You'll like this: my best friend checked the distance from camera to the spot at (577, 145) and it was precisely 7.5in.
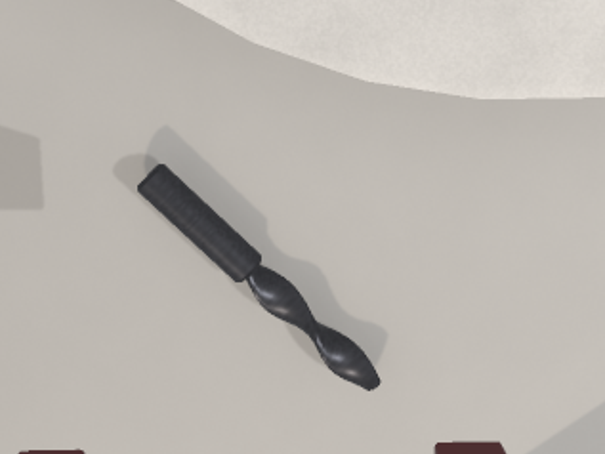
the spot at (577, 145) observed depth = 7.5in
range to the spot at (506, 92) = 6.7in
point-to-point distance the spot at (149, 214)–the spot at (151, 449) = 1.9in
